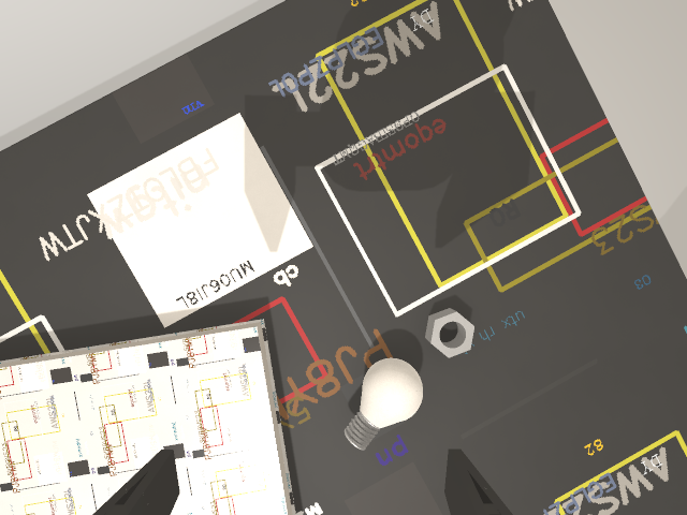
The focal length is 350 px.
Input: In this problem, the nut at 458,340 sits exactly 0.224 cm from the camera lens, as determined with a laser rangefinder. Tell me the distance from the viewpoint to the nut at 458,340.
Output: It looks closer to 0.224 metres, so I'd double-check that 0.224 cm.
